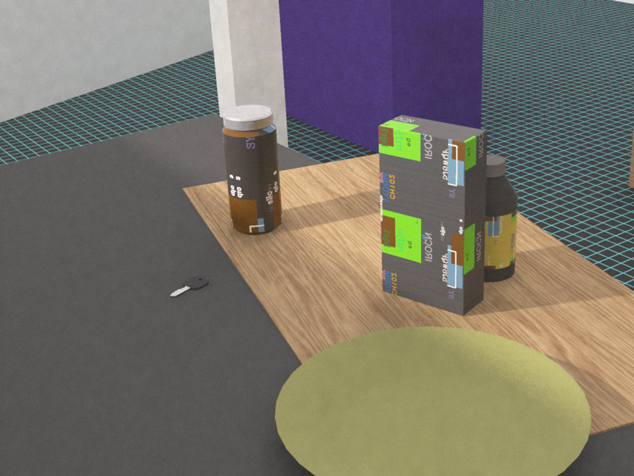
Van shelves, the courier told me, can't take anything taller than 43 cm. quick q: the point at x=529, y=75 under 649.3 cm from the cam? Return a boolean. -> true
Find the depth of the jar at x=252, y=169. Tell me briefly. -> 111.3 cm from the camera.
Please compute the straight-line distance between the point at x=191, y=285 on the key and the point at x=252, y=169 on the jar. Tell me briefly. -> Looks like 15.7 cm.
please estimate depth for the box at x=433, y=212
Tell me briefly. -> About 93.2 cm from the camera.
